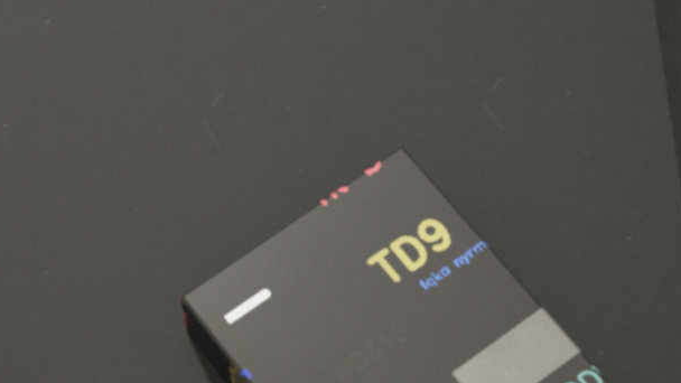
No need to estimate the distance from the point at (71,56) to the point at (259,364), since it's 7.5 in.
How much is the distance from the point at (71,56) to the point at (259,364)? 7.5 in
